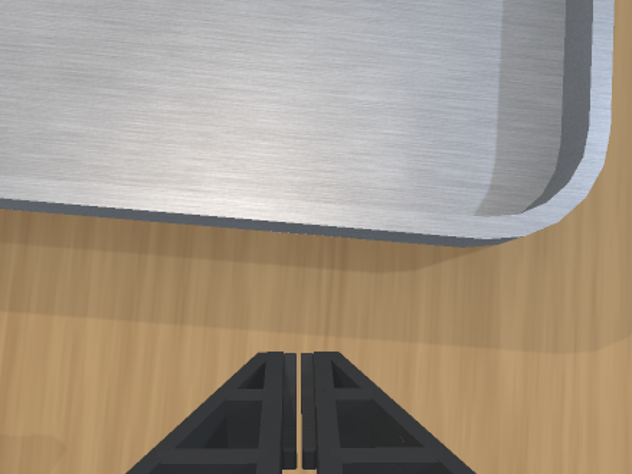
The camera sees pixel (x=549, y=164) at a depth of 204 millimeters.
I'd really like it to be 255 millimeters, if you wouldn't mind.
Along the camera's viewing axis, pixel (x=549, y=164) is 204 millimeters out.
